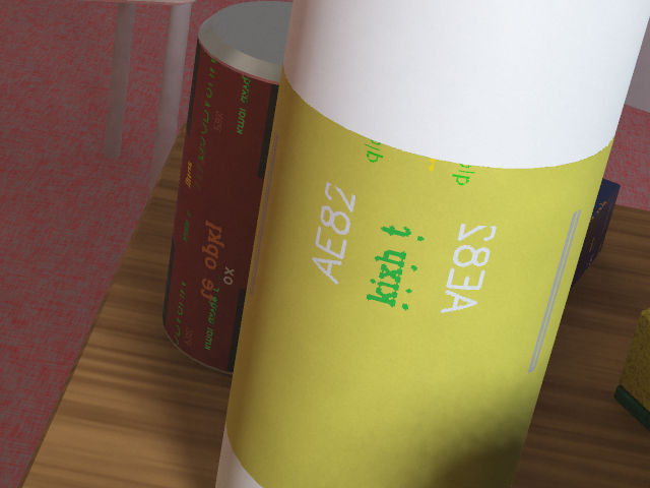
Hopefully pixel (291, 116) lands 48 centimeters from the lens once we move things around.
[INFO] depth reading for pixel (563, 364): 55 centimeters
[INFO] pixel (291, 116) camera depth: 35 centimeters
